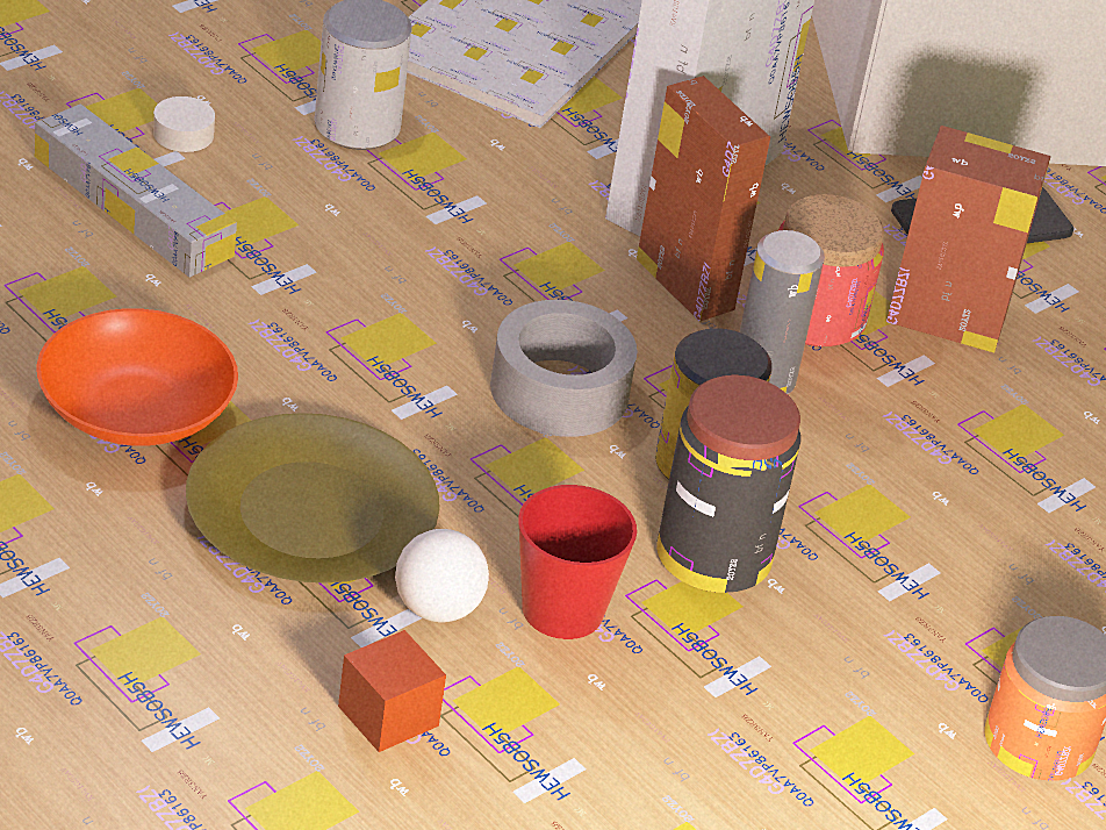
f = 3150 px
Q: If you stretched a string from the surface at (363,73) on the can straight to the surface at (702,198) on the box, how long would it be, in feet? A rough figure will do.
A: ~1 ft
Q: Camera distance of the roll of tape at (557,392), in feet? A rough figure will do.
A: ~8 ft
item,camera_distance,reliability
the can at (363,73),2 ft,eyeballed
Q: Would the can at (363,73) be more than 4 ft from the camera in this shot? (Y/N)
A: Y
